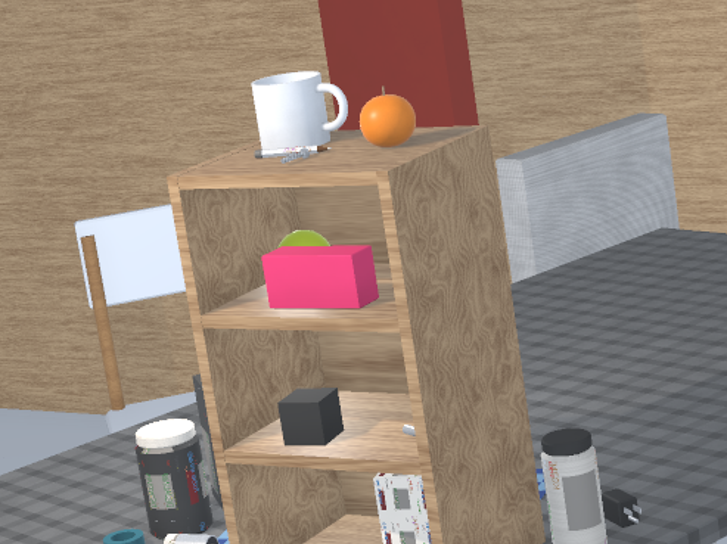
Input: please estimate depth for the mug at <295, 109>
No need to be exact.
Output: 2.5 meters
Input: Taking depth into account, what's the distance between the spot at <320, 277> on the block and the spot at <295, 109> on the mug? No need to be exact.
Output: 0.2 meters
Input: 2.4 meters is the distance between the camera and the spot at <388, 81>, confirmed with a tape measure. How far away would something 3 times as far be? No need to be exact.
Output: 7.2 meters
